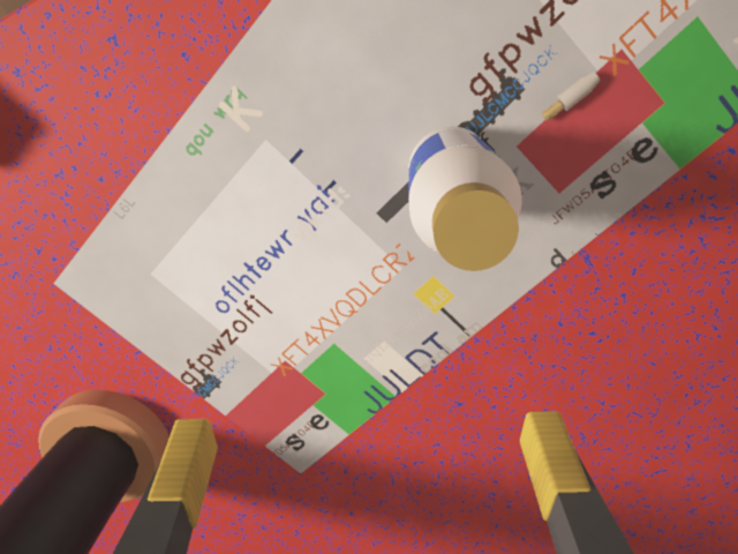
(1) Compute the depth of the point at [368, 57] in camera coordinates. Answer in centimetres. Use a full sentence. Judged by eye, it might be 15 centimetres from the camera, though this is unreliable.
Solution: The camera sees the point at [368, 57] at a depth of 27 centimetres.
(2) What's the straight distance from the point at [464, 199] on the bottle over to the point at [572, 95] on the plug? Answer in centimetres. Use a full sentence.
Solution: The Euclidean distance from the point at [464, 199] on the bottle to the point at [572, 95] on the plug measures 13 centimetres.
